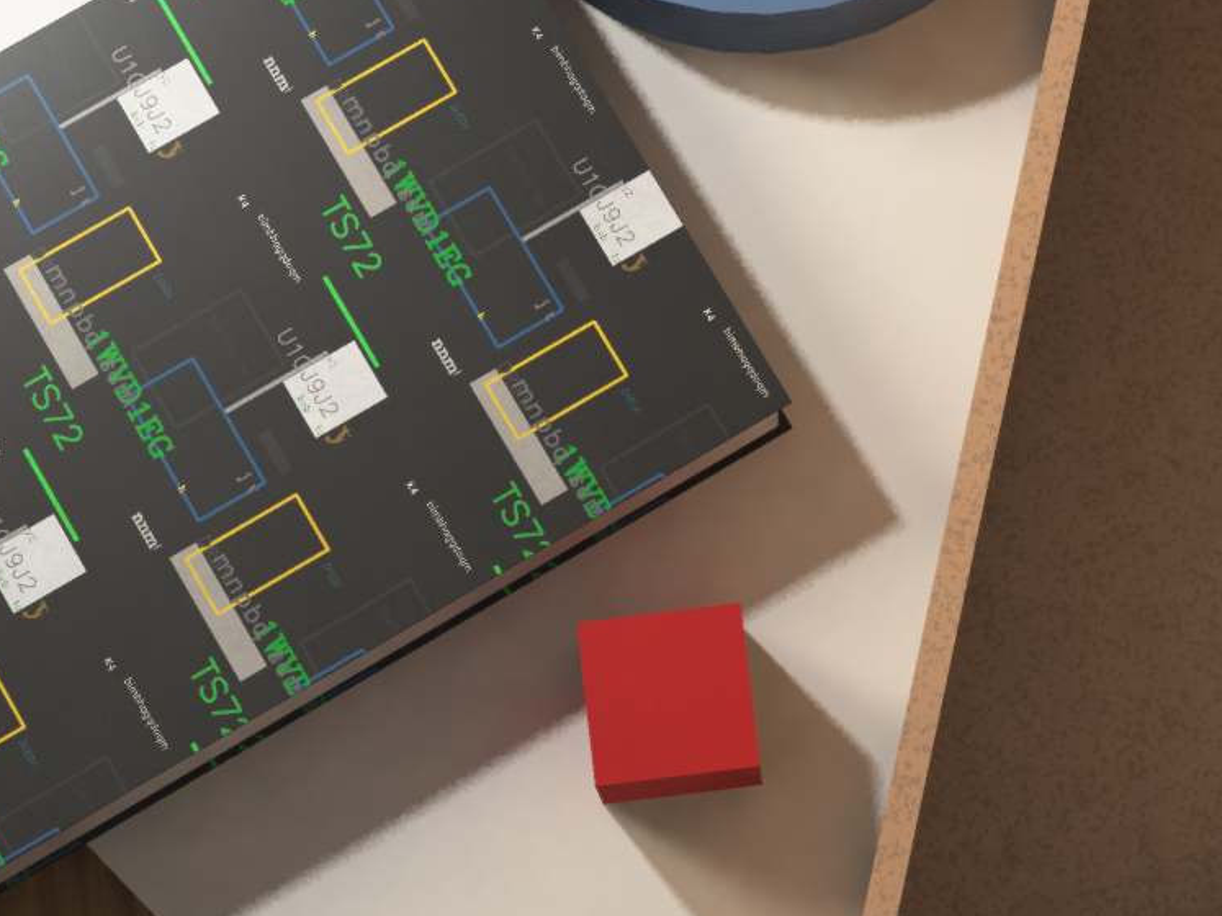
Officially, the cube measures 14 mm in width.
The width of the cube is 14 mm.
